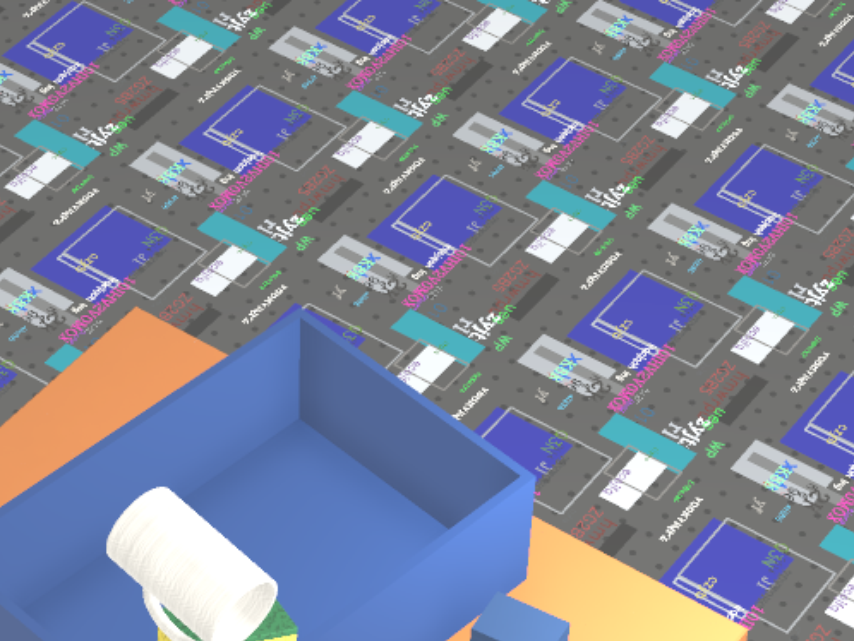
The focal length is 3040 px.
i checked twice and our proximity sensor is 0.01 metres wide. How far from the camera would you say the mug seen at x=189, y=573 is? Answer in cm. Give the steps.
Real span ≈ 12.8 cm
Edge pixels: (119, 520), (249, 633)
Span in the image = √((249 - 119)² + (633 - 520)²) = 172 px
Distance from the camera = focal length × real span / span in the image = 3040 × 12.8 / 172 = 226.2 cm
